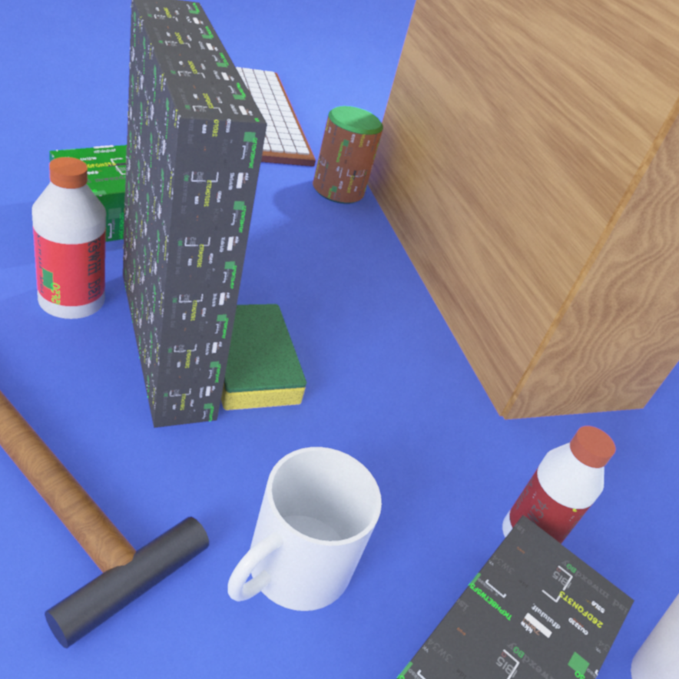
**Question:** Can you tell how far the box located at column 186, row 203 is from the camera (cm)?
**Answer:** 44.6

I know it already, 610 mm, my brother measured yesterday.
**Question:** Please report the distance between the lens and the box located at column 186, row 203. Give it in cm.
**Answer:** 61

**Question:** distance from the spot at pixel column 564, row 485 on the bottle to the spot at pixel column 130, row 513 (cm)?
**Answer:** 44.8

